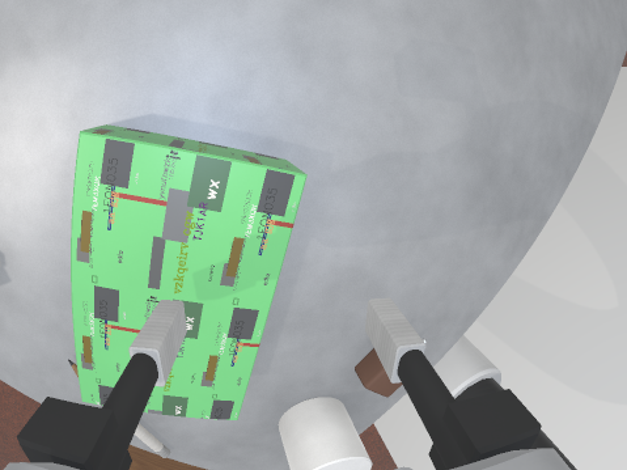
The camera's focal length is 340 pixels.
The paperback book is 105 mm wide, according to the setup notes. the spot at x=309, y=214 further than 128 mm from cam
yes
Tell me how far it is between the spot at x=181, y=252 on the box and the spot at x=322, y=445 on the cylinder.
167 mm
